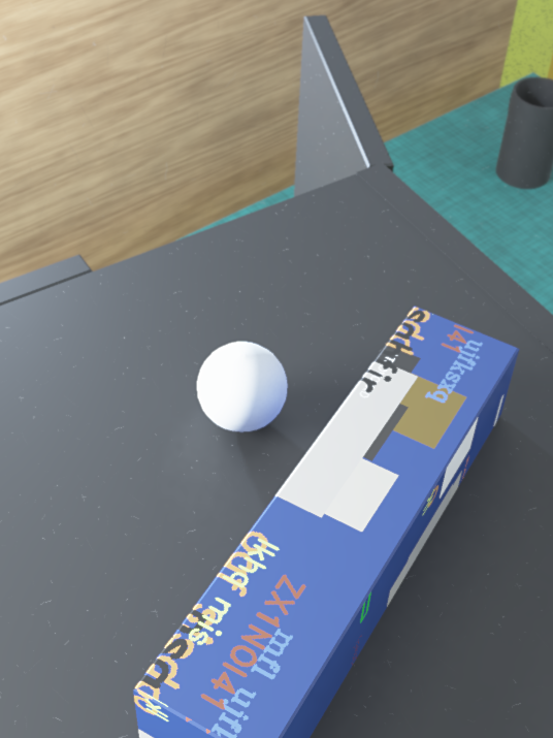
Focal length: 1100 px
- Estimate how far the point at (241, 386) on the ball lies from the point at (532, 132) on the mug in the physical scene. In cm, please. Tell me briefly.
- 97.4 cm or so.
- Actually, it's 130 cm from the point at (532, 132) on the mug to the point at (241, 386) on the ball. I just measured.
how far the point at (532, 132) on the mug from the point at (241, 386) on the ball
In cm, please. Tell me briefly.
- 130 cm
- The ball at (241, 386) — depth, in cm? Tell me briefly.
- 55.8 cm from the camera.
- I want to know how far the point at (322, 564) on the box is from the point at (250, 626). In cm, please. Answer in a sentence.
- I get 4.3 cm.
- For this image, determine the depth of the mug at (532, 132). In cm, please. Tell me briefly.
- 172.9 cm from the camera.
